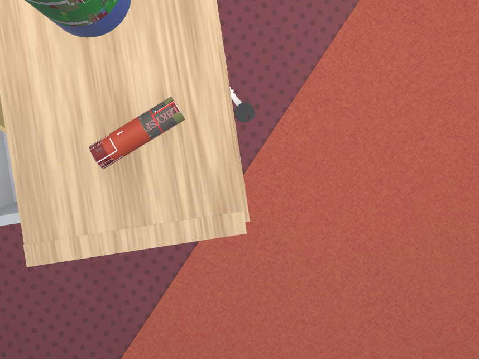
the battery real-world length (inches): 2.6
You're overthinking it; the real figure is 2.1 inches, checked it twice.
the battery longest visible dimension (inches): 2.1
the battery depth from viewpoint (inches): 11.5
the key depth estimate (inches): 22.7
